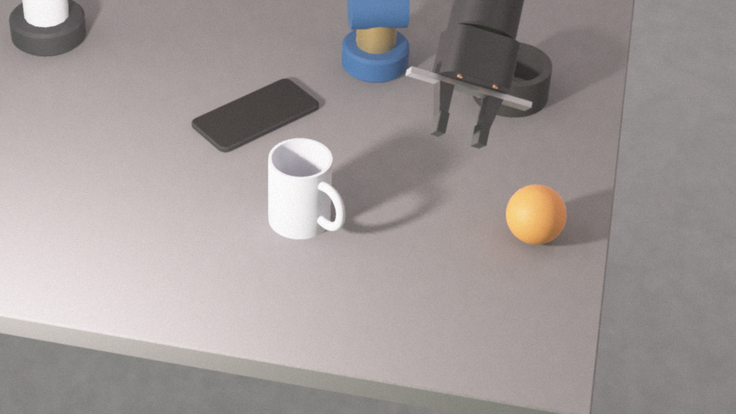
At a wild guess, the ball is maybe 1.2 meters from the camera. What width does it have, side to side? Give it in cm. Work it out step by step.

Depth ≈ 171.6 cm
Opposite edges: (506, 214), (566, 214)
Apparent span = 566 - 506 = 60 px
Focal length ≈ 1560 px
Physical span = depth * apparent span / focal length = 171.6 * 60 / 1560 = 6.6 cm
